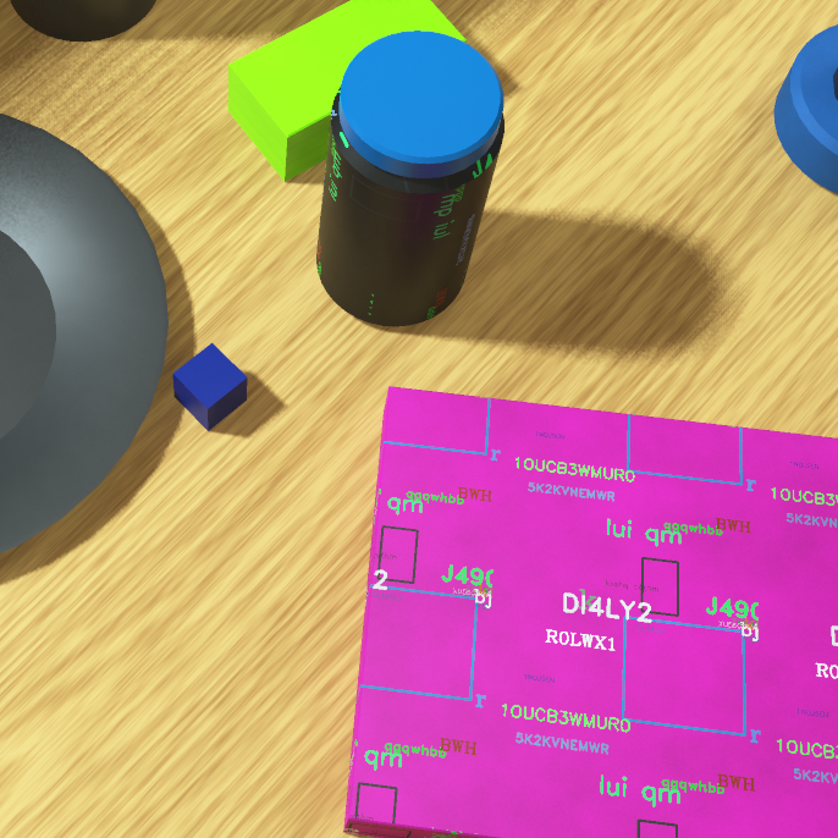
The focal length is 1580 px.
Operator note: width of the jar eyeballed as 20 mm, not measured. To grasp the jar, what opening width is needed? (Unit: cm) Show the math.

Depth ≈ 70.6 cm
Edges: (327, 156), (485, 199)
Size in pixels = sqrt((485 - 327)^2 + (199 - 156)^2) = 164 px
Real size = depth * size in pixels / focal length = 70.6 * 164 / 1580 = 7.3 cm
